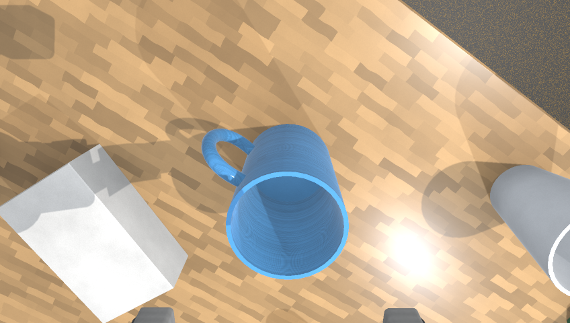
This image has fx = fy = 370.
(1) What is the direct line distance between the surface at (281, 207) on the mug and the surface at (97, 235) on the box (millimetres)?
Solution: 158 mm.
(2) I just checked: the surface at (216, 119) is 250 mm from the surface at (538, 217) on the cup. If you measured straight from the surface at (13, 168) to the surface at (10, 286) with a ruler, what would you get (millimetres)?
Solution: 132 mm.
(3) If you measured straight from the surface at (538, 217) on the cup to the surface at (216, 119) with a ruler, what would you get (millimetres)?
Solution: 250 mm.
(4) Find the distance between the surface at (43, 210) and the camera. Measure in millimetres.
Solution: 283 mm.
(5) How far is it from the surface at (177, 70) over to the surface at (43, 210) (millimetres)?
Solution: 150 mm.
